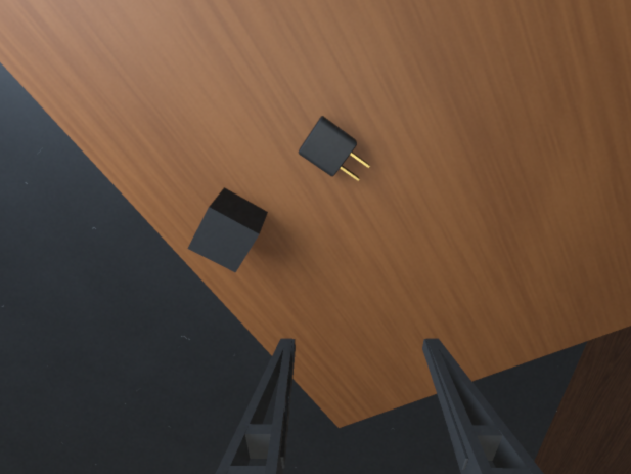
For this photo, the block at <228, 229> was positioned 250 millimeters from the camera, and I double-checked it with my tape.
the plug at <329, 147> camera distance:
244 millimeters
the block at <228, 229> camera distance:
250 millimeters
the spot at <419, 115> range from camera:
246 millimeters
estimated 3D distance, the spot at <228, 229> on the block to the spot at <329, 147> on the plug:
94 millimeters
